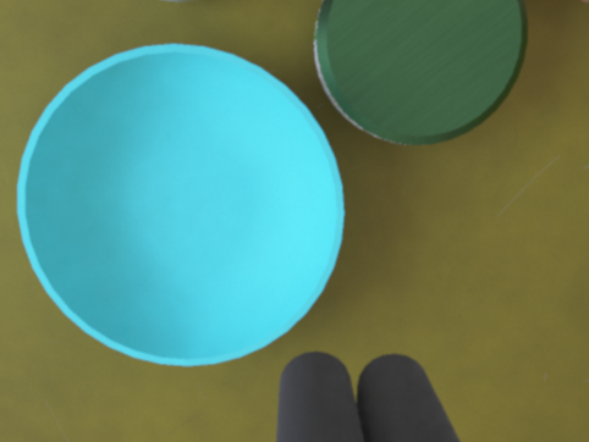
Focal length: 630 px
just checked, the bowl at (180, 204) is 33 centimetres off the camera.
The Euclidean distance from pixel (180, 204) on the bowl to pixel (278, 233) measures 5.3 centimetres.
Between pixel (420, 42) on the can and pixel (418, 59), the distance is 0.7 centimetres.
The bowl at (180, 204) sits 33 centimetres from the camera.
